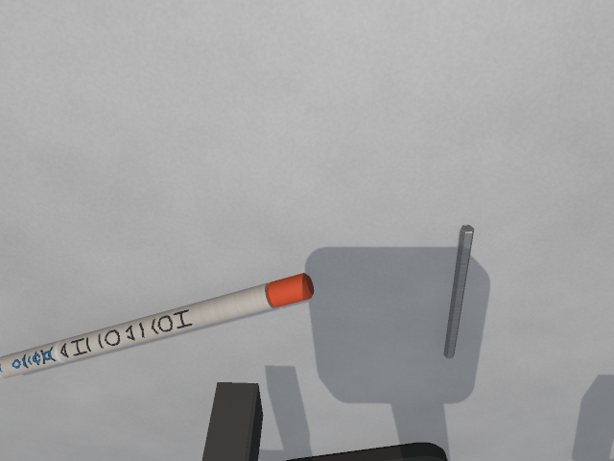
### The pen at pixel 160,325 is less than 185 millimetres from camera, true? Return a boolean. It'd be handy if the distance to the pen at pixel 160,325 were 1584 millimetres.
True.

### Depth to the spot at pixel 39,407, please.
192 millimetres.

